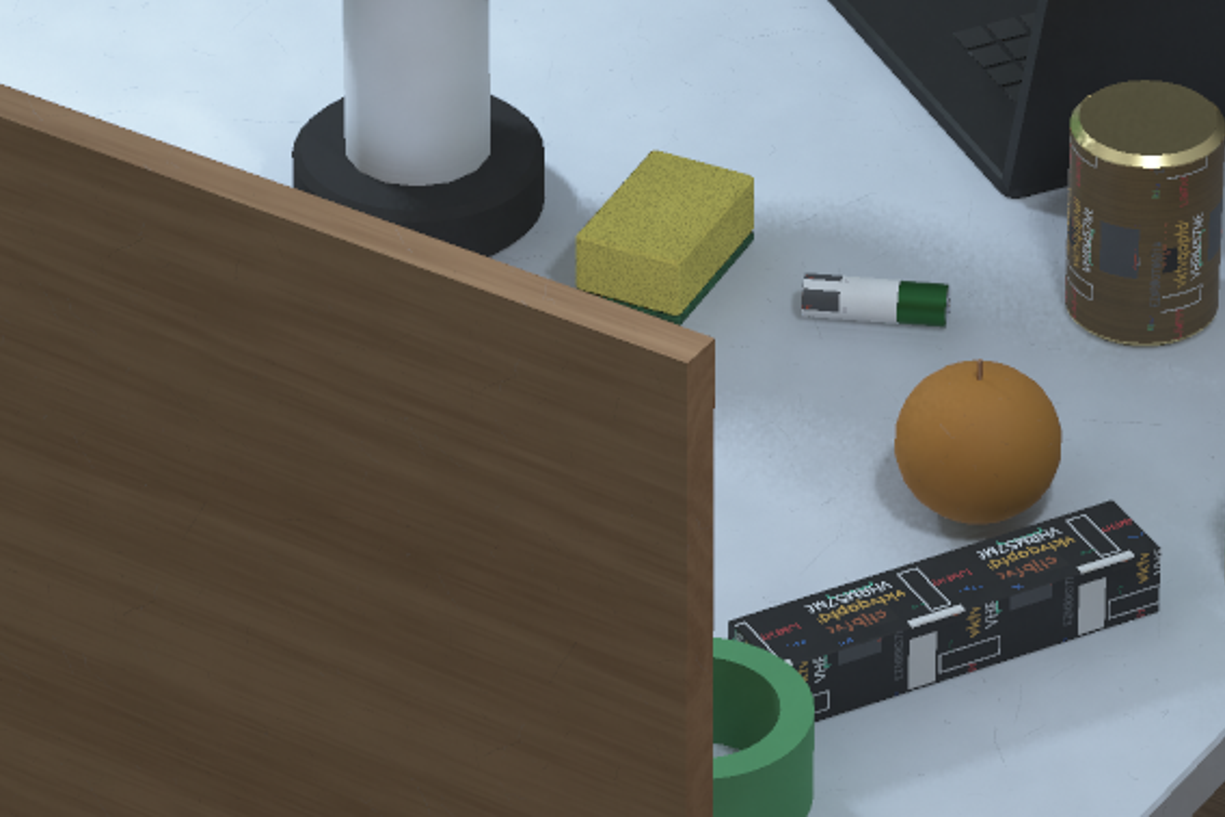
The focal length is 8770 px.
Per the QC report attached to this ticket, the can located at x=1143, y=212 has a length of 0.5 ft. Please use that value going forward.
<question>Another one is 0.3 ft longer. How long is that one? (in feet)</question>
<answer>0.8 ft</answer>
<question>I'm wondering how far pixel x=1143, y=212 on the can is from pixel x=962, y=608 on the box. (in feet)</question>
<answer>1.1 ft</answer>
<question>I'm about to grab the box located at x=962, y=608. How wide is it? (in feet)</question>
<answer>0.2 ft</answer>
